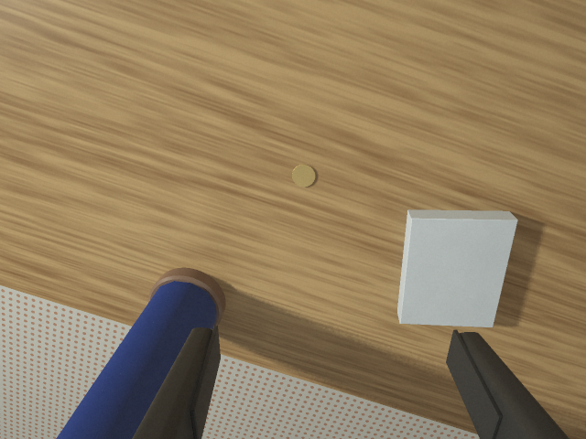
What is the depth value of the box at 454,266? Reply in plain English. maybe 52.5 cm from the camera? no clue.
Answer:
40.7 cm from the camera.
